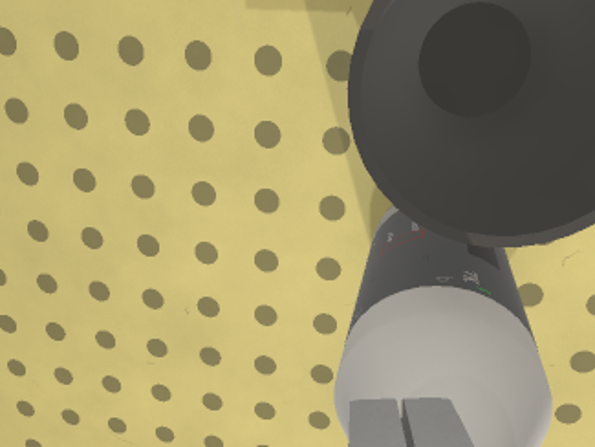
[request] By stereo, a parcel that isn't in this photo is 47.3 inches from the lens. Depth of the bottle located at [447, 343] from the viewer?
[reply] 4.9 inches
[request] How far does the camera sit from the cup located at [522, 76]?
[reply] 8 inches
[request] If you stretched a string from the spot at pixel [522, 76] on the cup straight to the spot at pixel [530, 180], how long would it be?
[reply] 3.1 inches
